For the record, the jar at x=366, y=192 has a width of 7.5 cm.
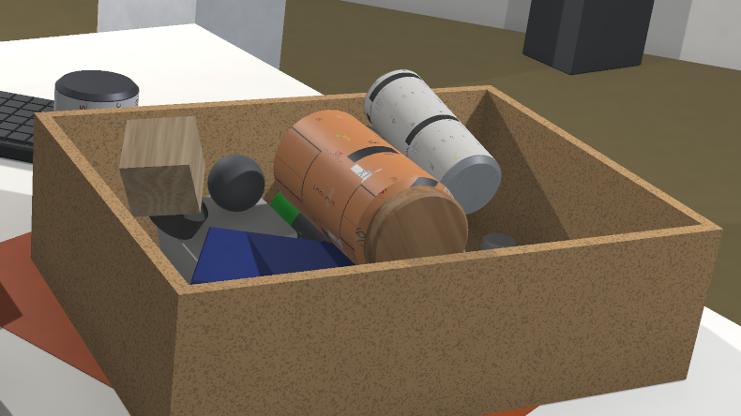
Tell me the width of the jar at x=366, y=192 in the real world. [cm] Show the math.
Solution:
Real size ≈ 7.5 cm (from the question)
So the width is 7.5 cm.
